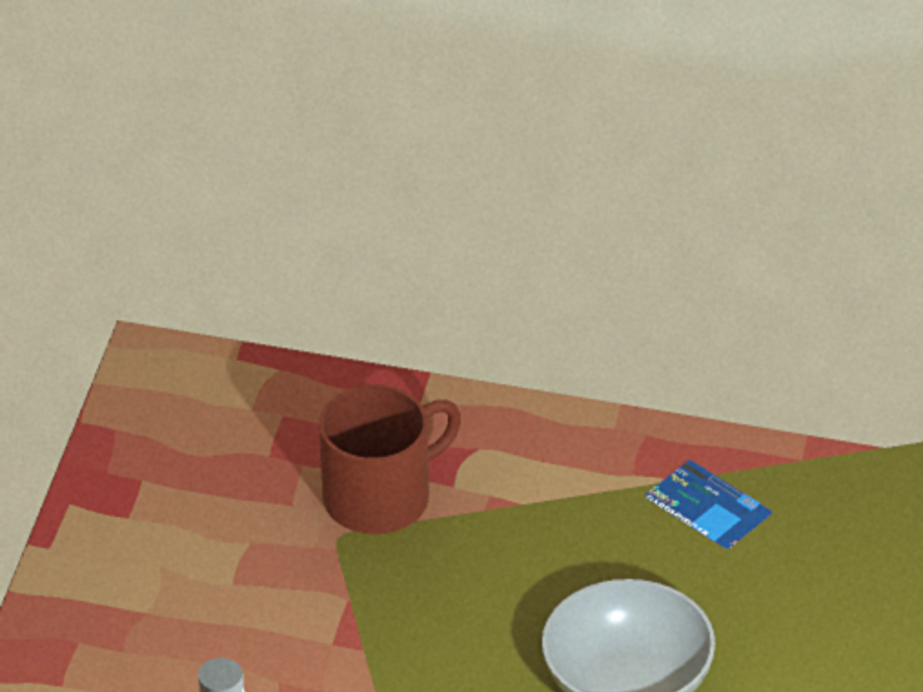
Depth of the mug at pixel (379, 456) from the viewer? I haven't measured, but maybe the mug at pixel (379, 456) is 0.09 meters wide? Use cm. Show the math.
Actual size ~ 8.7 cm
Edges: (320, 446), (428, 472)
Size in the image = sqrt((428 - 320)**2 + (472 - 446)**2) = 111 px
Focal length ~ 5690 px
Depth = focal length * actual size / size in the image = 5690 * 8.7 / 111 = 446.0 cm
